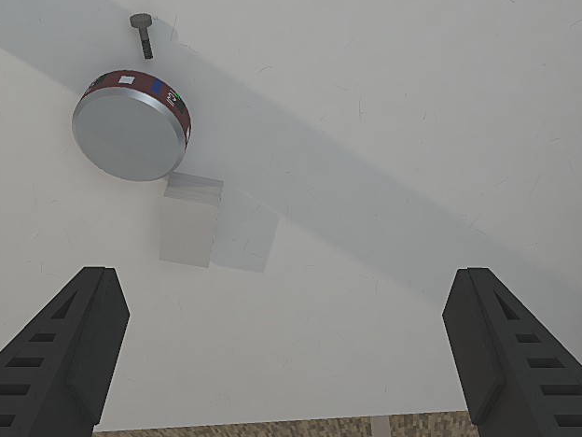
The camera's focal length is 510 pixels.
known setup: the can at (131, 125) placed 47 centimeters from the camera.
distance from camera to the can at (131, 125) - 47 centimeters.
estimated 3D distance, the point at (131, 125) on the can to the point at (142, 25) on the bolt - 9 centimeters.
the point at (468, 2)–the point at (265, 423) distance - 275 centimeters.
